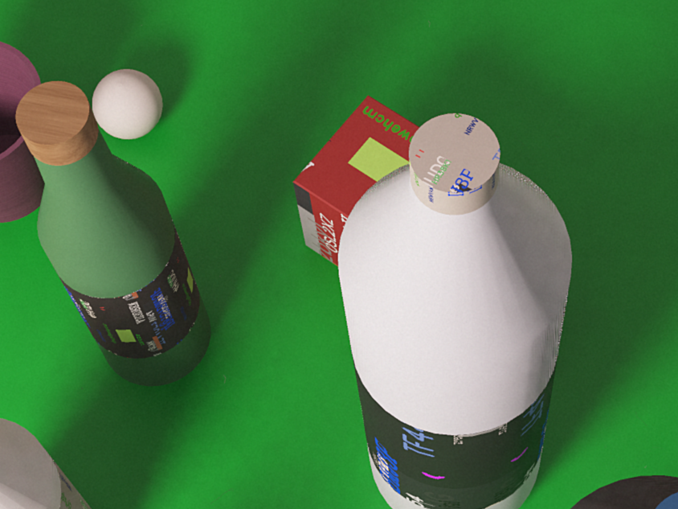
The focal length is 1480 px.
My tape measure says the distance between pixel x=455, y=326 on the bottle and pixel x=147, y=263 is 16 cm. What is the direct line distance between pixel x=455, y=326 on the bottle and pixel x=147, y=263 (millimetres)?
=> 160 mm
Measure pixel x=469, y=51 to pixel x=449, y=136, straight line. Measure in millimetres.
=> 316 mm
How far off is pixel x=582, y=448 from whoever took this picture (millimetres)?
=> 613 mm
